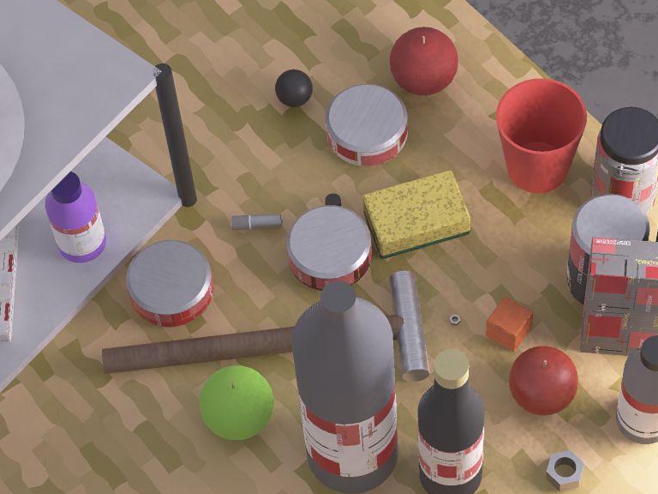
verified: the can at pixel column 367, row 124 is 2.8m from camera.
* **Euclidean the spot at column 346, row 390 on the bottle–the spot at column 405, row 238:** 0.43m
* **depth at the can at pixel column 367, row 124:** 2.8m
